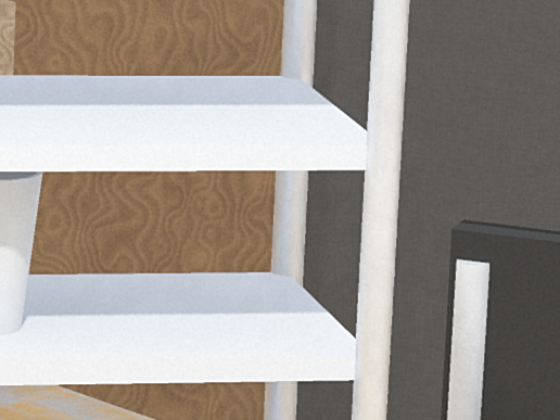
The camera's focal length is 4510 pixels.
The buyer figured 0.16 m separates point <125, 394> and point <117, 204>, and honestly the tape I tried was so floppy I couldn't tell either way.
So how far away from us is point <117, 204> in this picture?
4.93 m
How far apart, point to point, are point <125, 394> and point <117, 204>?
0.22 m
